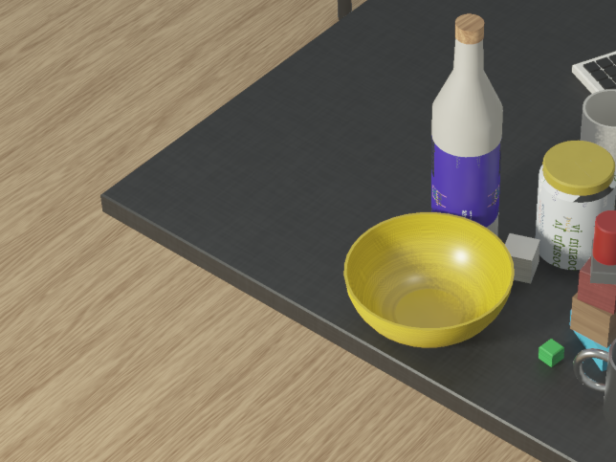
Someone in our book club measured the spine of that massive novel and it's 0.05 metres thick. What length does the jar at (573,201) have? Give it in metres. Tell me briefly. Estimated 0.15 metres.
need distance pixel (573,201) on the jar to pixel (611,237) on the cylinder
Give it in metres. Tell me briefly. ~0.14 metres
